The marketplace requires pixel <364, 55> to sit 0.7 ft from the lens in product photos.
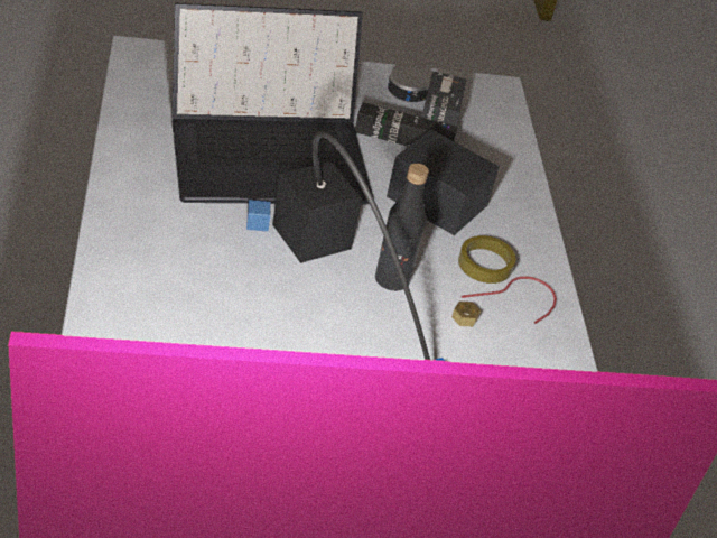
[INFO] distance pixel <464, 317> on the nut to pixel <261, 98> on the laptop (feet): 2
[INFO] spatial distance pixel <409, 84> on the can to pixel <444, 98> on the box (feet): 0.4
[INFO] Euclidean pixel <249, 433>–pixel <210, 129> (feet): 3
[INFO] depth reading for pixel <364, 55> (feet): 12.3
